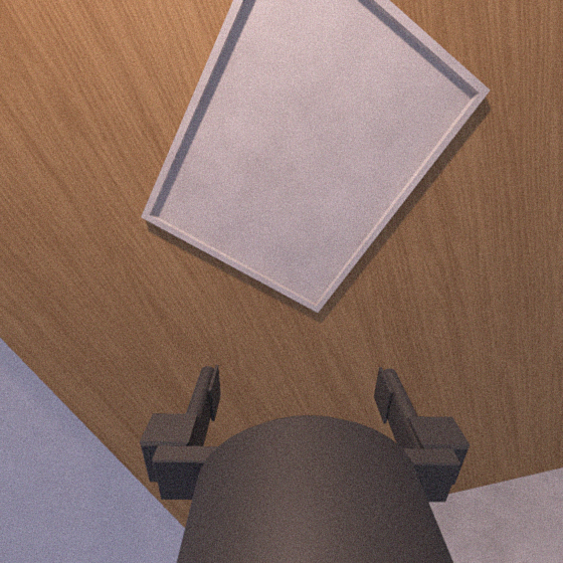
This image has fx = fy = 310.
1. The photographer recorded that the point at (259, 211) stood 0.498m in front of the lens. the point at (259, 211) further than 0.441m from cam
yes
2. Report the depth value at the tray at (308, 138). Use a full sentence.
The depth at the tray at (308, 138) is 0.452m.
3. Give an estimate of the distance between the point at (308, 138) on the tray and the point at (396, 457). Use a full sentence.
In the real scene, the point at (308, 138) on the tray and the point at (396, 457) are separated by 0.439m, point to point.
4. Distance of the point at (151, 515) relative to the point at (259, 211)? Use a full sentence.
Taking depth into account, the point at (259, 211) and the point at (151, 515) are 2.898m apart.
